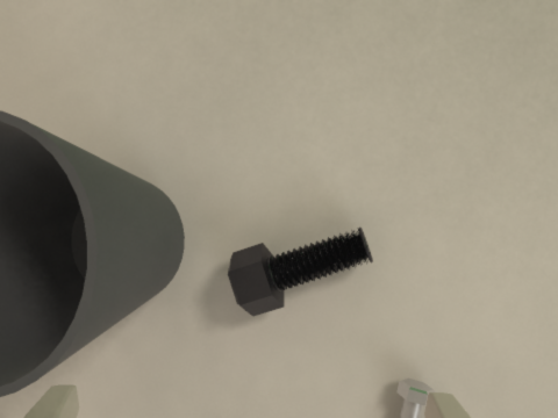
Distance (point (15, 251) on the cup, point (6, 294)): 2 centimetres
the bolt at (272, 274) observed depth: 19.8 centimetres
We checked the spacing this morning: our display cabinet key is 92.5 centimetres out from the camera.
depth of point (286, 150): 21.7 centimetres
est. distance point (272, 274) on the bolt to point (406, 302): 5.9 centimetres
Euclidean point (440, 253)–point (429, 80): 7.3 centimetres
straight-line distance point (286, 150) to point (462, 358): 11.5 centimetres
